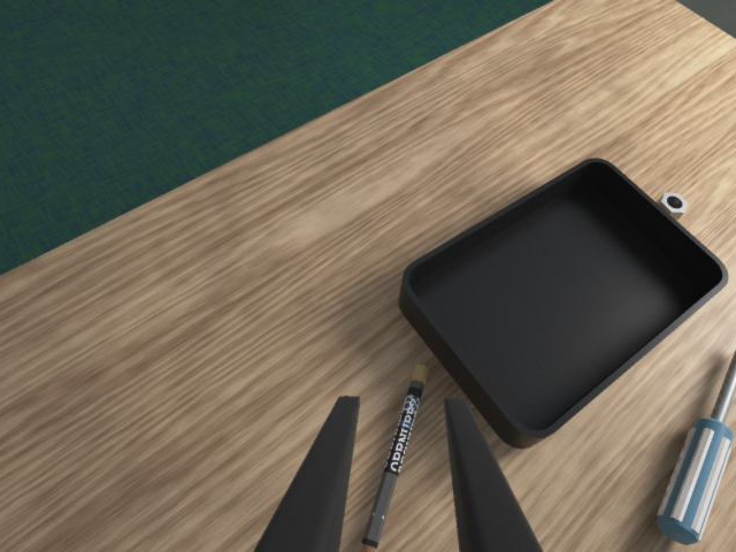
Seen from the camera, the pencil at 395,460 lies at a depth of 28.5 centimeters.
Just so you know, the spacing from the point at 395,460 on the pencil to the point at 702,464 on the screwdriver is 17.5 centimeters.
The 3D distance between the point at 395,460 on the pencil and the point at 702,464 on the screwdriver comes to 17.5 centimeters.
